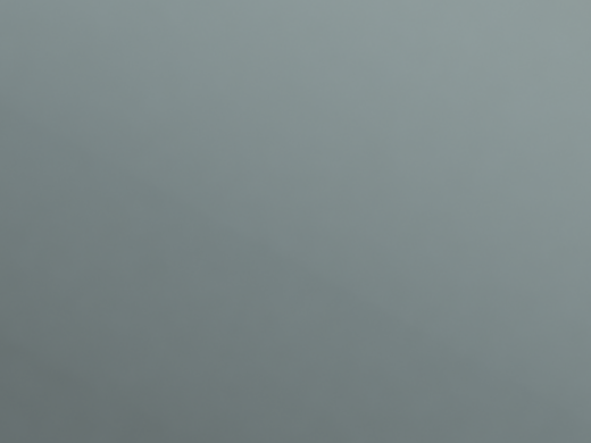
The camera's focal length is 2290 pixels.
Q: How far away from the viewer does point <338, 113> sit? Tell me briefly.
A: 0.196 m, roughly.
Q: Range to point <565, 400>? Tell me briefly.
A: 0.199 m or so.
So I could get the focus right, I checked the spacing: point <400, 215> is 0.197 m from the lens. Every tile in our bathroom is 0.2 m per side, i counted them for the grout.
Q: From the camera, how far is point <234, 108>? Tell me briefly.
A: 0.194 m.
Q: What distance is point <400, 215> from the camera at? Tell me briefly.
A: Based on your figure, 0.197 m.
